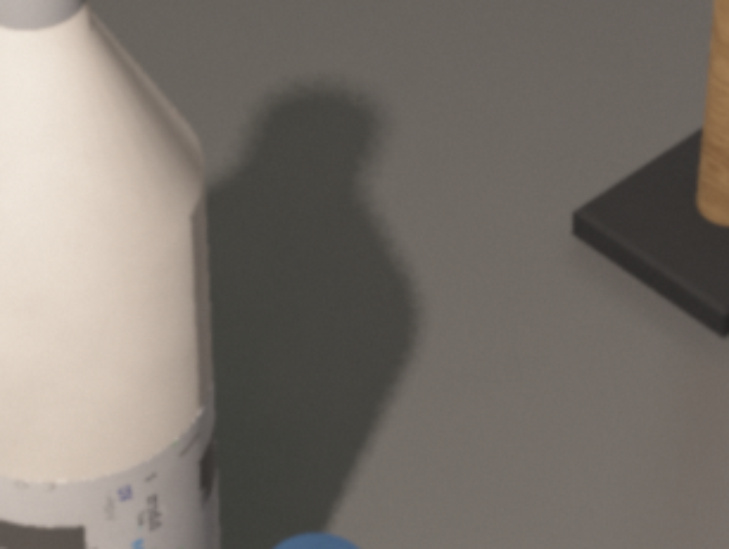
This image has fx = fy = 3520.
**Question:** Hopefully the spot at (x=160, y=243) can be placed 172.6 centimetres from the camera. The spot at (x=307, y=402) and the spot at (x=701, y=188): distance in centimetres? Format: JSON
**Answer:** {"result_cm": 16.6}

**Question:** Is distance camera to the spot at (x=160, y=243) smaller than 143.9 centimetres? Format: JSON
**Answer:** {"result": true}

